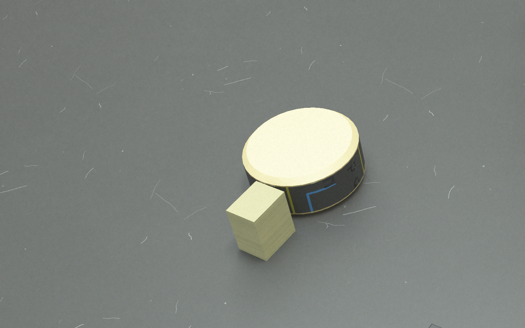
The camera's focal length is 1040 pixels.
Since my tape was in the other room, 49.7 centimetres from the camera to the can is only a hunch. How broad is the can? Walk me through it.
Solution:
Depth ≈ 72.8 cm
Opposite edges: (247, 175), (361, 146)
Span in the image = √((361 − 247)² + (175 − 146)²) = 118 px
True span = depth × span in the image ÷ focal length = 72.8 × 118 ÷ 1040 = 8.3 cm
